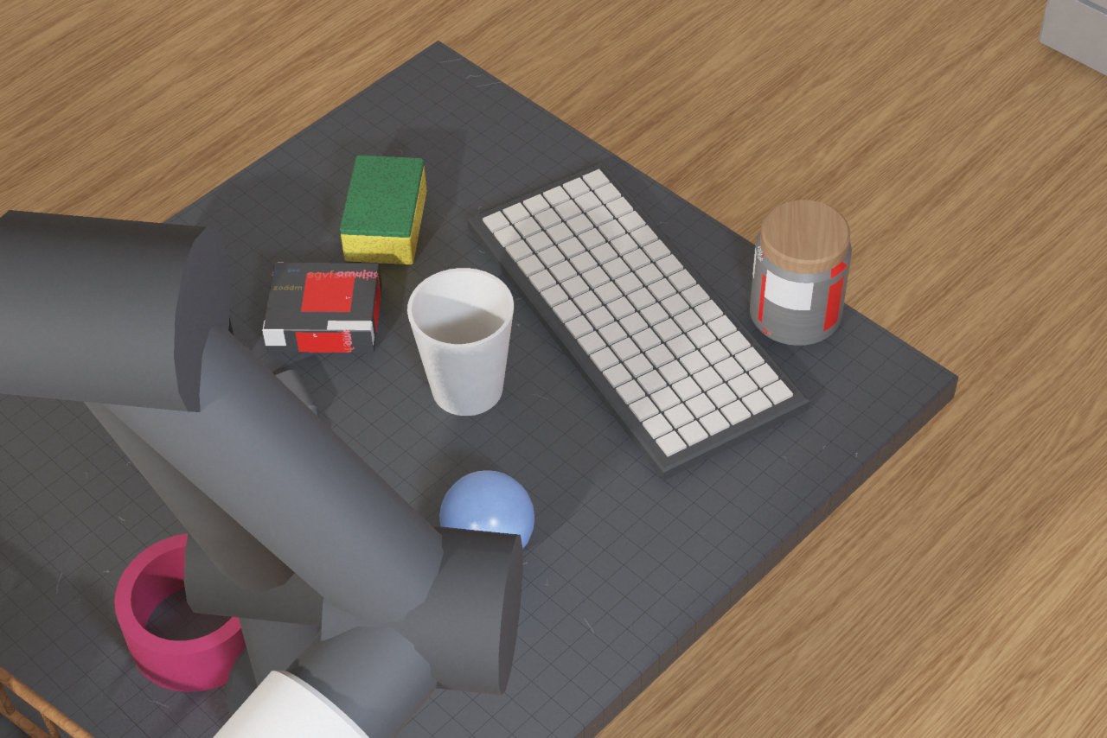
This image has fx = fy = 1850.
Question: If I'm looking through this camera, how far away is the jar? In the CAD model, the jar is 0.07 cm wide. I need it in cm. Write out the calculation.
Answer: 0.07 cm can't be right, so I'll go by the picture.
True size: about 7.0 cm
Edges: (753, 266), (847, 278)
Apparent size = sqrt((847 - 753)^2 + (278 - 266)^2) = 95 px
Depth = focal length * true size / apparent size = 1850 * 7.0 / 95 = 136.3 cm
